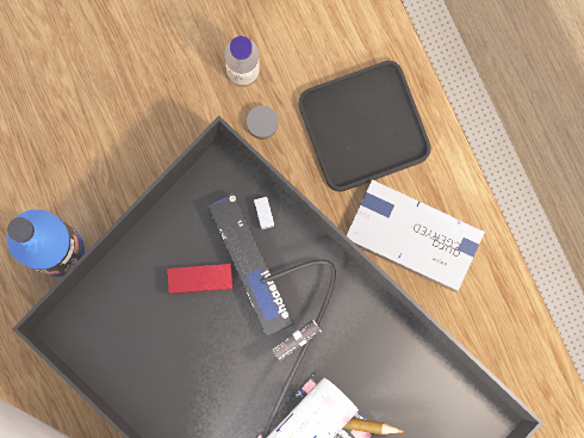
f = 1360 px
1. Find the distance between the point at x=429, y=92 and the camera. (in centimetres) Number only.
197
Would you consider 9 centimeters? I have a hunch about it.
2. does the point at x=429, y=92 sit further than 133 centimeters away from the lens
Yes.
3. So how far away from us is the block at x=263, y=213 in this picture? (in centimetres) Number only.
192
